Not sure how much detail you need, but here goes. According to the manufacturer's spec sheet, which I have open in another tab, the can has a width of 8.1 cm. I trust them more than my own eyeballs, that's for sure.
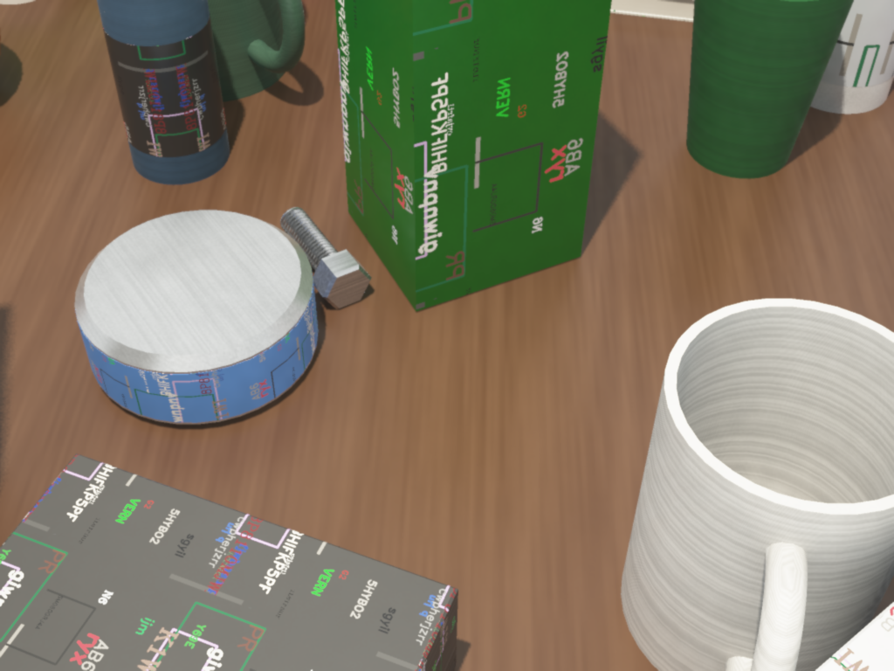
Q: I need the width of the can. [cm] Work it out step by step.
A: Real size = 8.1 cm (your figure)
There's nothing to calculate: the width is 8.1 cm.
